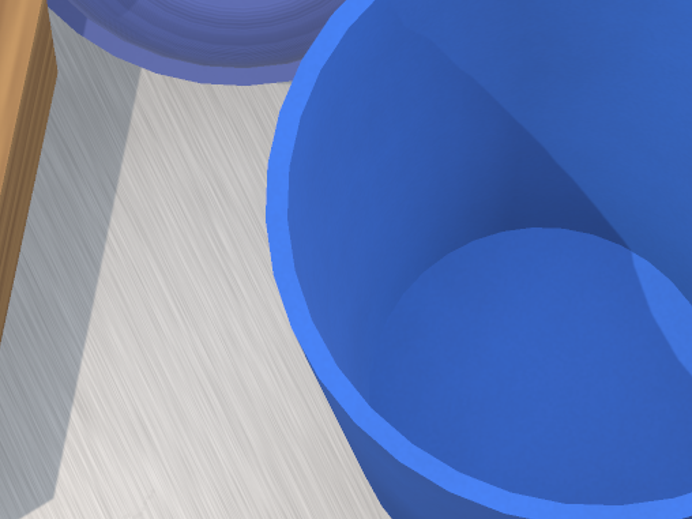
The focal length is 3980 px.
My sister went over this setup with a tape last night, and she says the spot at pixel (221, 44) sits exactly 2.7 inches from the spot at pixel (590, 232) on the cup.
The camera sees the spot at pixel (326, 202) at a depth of 22.9 inches.
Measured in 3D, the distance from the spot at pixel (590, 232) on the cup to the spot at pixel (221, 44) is 2.7 inches.
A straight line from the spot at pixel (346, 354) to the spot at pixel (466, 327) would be 1.6 inches long.
